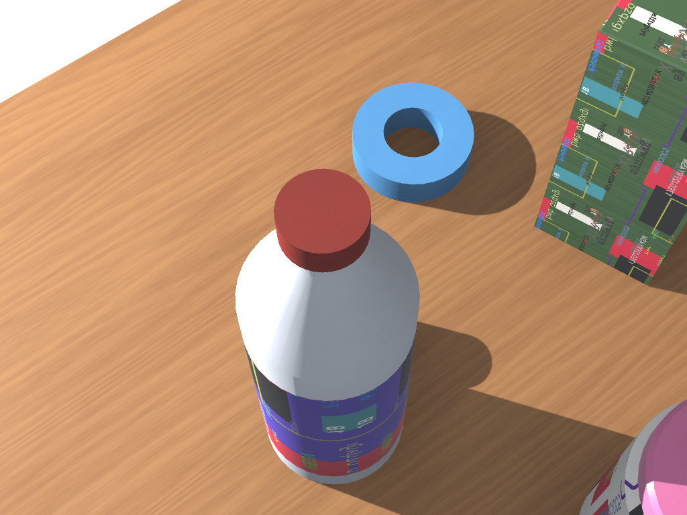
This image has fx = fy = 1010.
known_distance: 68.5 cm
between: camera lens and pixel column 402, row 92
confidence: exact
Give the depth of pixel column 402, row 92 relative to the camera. 68.5 cm
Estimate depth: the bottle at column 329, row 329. 41.5 cm
